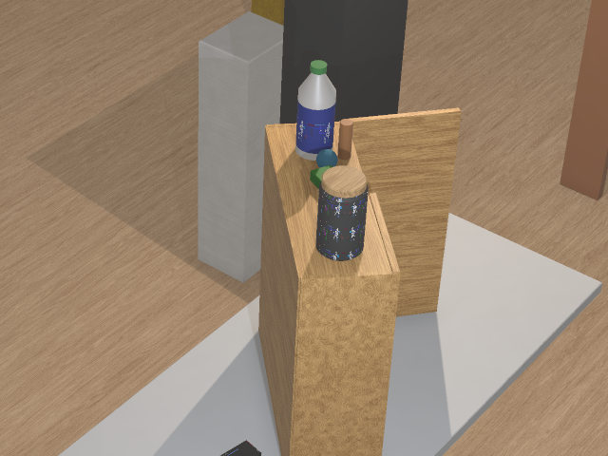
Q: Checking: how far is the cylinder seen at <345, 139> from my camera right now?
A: roughly 2.87 m
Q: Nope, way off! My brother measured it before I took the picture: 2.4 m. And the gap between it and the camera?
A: 2.4 m
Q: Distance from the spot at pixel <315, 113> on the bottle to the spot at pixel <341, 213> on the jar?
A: roughly 0.26 m
